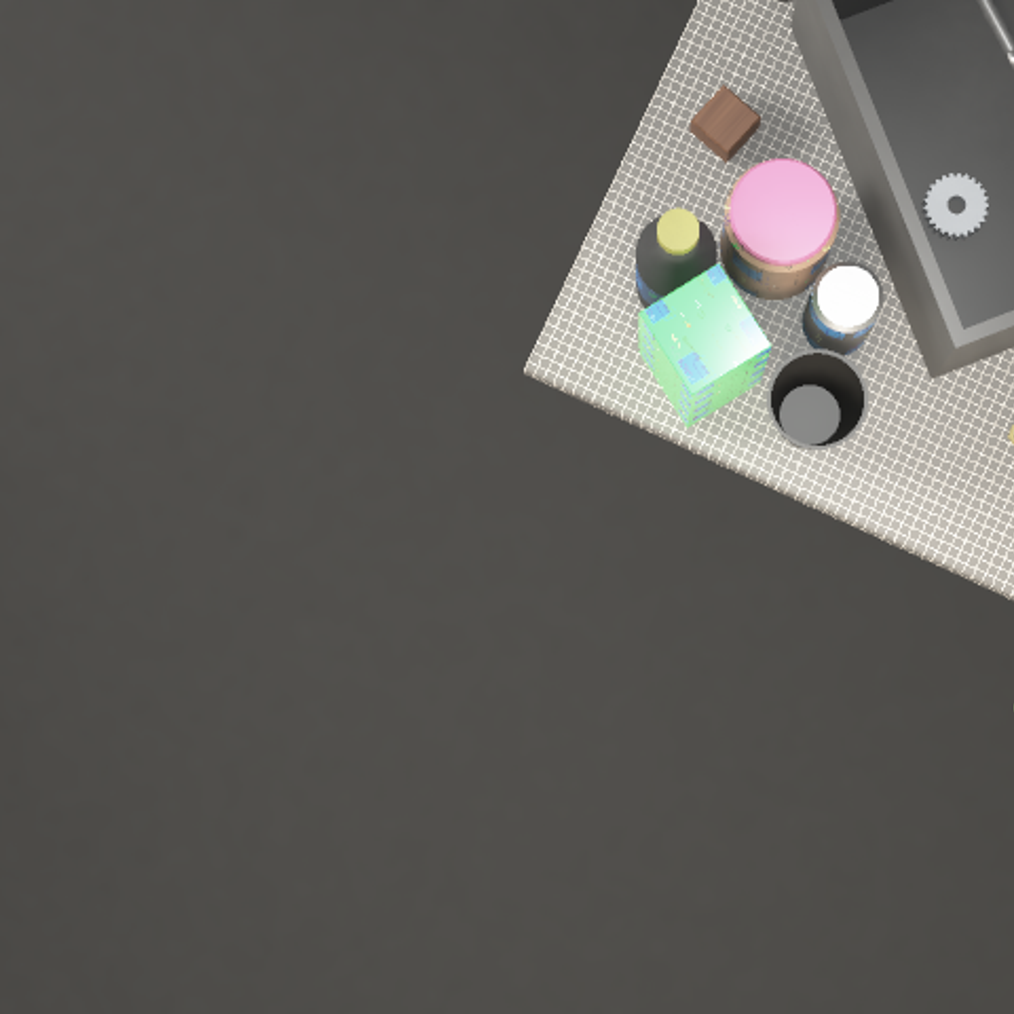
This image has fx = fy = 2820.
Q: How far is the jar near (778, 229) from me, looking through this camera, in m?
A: 2.05 meters
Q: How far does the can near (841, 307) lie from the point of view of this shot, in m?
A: 2.06 meters
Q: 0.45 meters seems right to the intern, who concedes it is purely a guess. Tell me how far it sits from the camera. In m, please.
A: 2.06 meters
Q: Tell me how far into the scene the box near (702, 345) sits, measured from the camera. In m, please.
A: 1.99 meters
